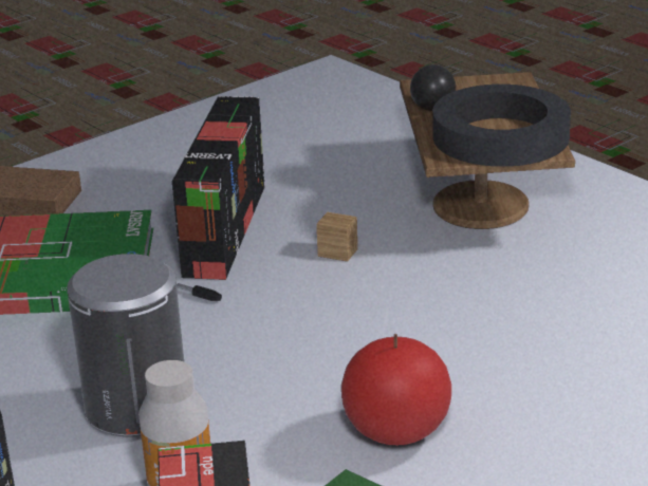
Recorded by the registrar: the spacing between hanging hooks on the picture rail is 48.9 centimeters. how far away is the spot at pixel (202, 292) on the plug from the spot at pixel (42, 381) 15.8 centimeters
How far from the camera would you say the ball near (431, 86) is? Approximately 128.2 centimeters.
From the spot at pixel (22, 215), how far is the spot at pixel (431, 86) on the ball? 38.3 centimeters or so.
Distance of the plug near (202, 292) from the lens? 120.7 centimeters, roughly.
